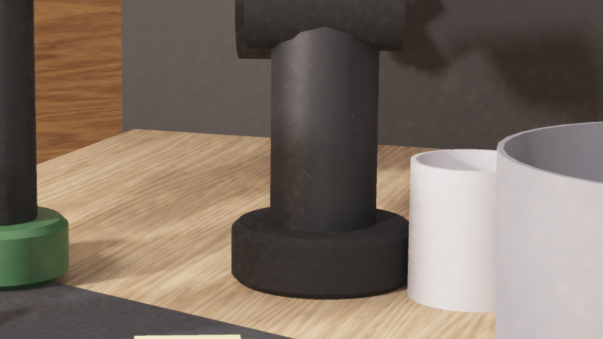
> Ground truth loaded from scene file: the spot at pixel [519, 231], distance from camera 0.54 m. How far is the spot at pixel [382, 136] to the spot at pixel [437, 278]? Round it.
0.4 m
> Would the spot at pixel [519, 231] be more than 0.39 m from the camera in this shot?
yep
